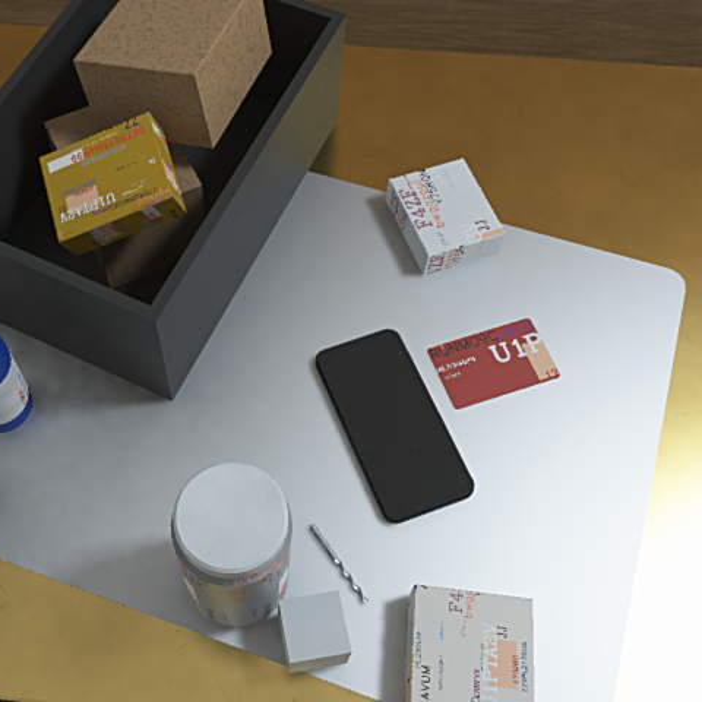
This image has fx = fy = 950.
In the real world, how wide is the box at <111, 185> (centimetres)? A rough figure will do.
9 centimetres
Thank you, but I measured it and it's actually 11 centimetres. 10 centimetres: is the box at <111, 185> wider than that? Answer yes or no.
yes
